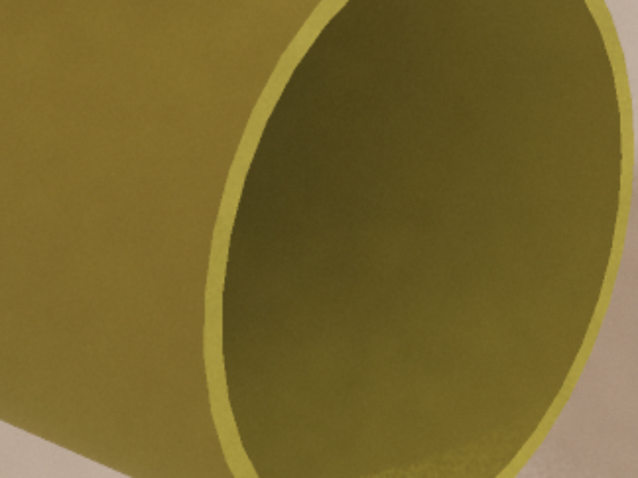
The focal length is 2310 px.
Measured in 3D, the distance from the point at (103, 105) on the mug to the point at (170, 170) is 0.6 inches.
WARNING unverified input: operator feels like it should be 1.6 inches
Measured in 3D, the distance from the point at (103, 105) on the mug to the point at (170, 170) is 0.6 inches.
